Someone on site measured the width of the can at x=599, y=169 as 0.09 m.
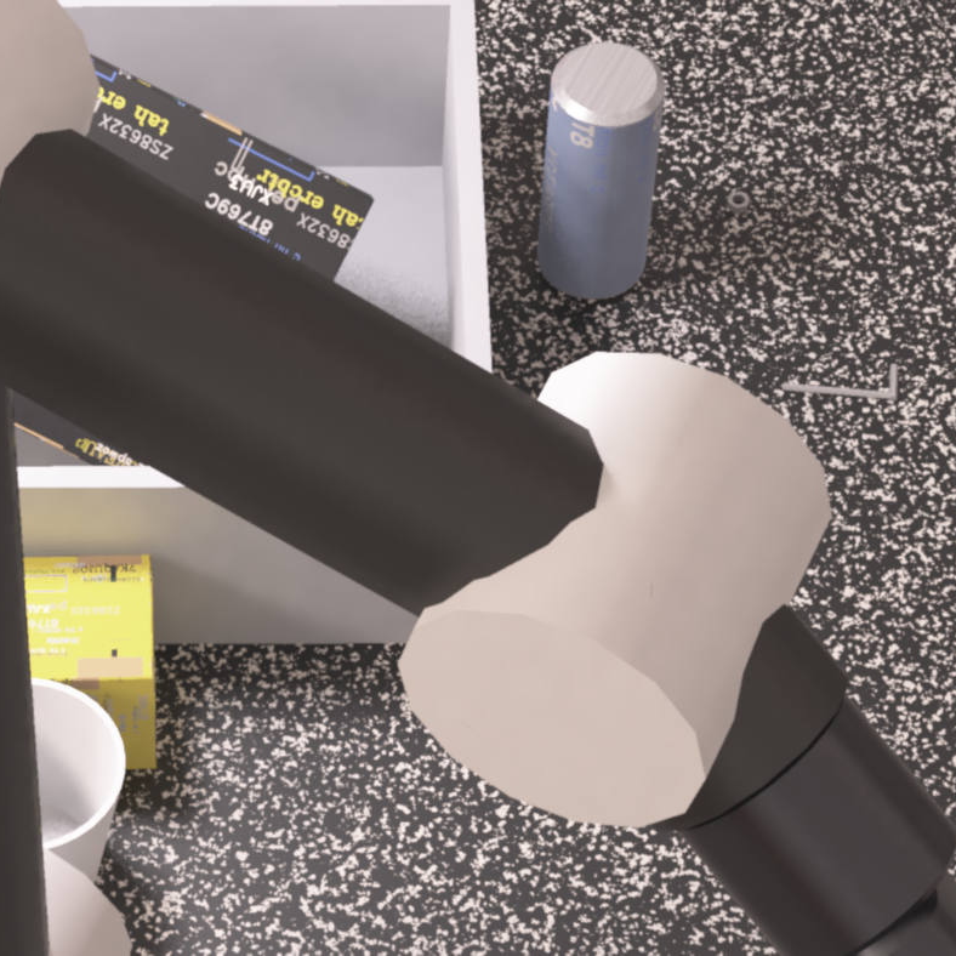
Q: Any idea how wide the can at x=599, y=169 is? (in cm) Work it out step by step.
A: Physical span = 9.0 cm, as given
No estimate is needed, so the answer is 9.0 cm.
